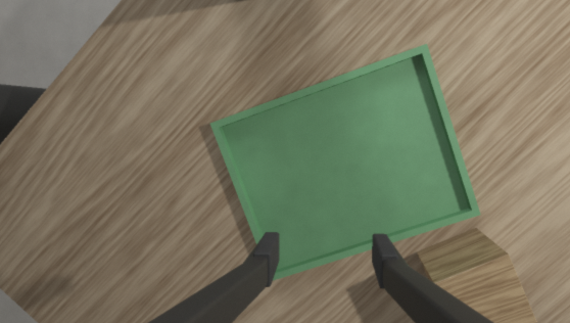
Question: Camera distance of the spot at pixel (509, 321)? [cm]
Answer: The range from the camera to the spot at pixel (509, 321) is 23 cm.

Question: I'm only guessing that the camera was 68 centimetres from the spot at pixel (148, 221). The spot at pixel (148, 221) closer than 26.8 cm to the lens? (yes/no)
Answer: No.

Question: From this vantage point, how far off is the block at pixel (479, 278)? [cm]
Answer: The block at pixel (479, 278) has a depth from the camera of 22.9 cm.

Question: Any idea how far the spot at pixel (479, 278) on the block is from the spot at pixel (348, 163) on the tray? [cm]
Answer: The 3D distance between the spot at pixel (479, 278) on the block and the spot at pixel (348, 163) on the tray comes to 13.7 cm.

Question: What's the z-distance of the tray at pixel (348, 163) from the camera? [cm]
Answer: Seen from the camera, the tray at pixel (348, 163) lies at a depth of 29 cm.

